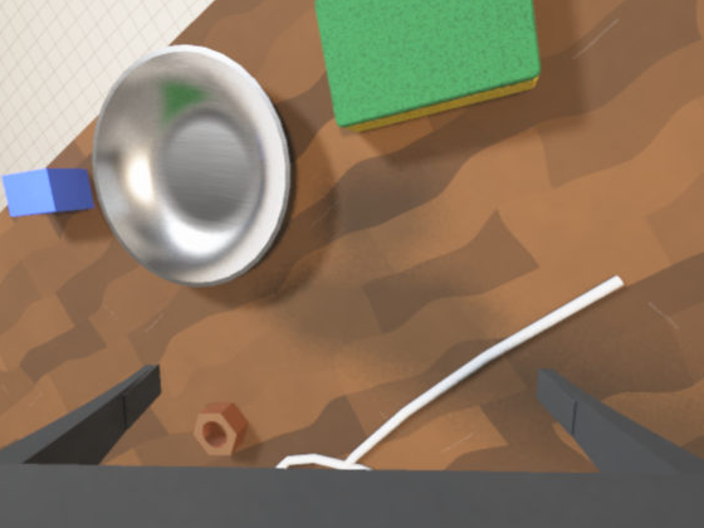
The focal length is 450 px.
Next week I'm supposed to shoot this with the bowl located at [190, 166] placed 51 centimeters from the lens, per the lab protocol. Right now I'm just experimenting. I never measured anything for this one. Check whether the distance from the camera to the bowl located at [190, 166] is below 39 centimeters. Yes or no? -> Yes.
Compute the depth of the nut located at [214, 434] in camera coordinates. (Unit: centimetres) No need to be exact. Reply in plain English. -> The depth is 33 centimeters.
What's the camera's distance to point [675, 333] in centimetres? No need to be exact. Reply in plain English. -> Point [675, 333] sits about 23 centimeters away.
